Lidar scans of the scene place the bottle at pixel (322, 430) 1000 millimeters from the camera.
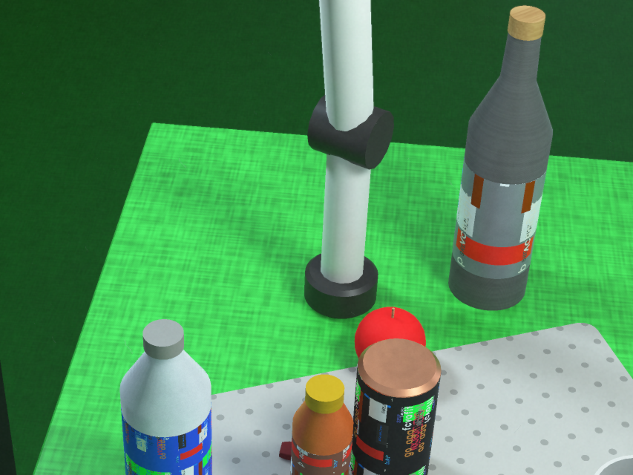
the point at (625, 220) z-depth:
1371 millimeters.
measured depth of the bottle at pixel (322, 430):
1000 millimeters.
